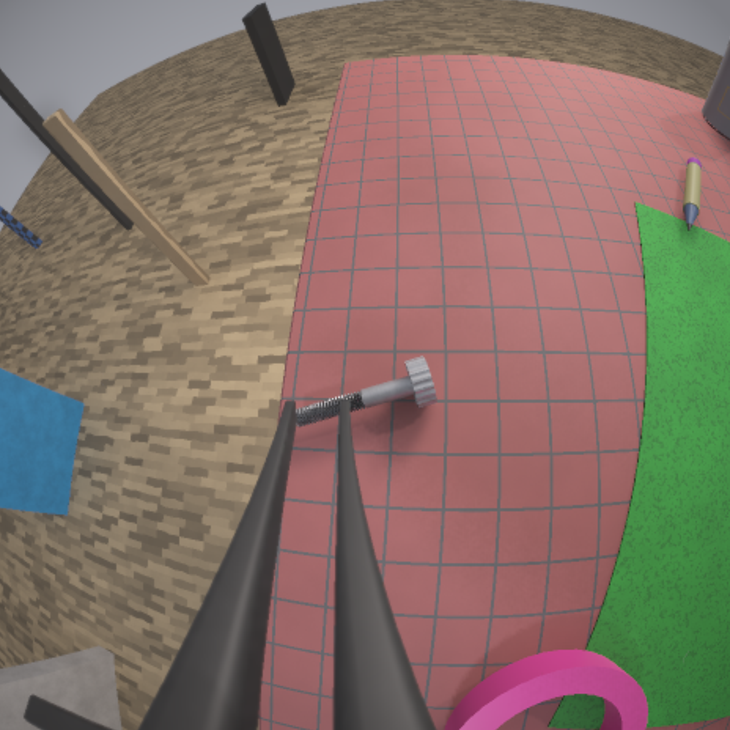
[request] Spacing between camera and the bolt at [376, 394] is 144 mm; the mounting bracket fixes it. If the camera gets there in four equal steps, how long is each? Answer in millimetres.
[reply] 36 mm
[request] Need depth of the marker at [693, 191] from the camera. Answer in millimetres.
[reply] 155 mm
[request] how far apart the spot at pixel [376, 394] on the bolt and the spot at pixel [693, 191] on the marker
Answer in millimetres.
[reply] 240 mm
